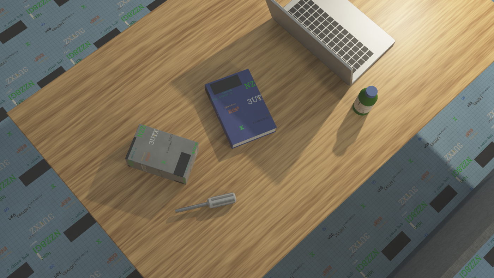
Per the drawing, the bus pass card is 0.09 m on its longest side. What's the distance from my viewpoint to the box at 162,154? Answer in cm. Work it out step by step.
True size ≈ 16.4 cm
Endpoints: (131, 144), (193, 164)
Apparent size = √((193 − 131)² + (164 − 144)²) = 65 px
Focal length ≈ 580 px
Depth = focal length × true size ÷ apparent size = 580 × 16.4 ÷ 65 = 146.3 cm
